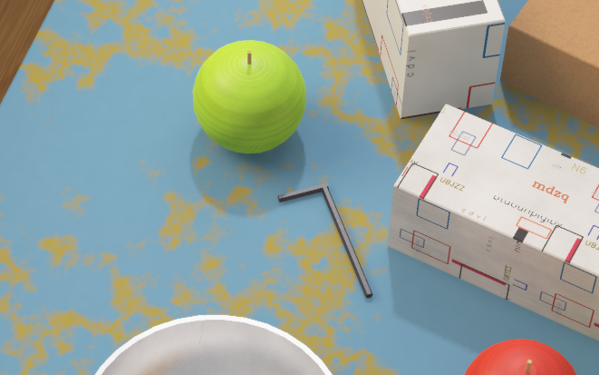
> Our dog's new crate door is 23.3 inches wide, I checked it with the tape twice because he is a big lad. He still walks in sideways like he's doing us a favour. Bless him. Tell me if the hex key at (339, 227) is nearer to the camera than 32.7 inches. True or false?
false
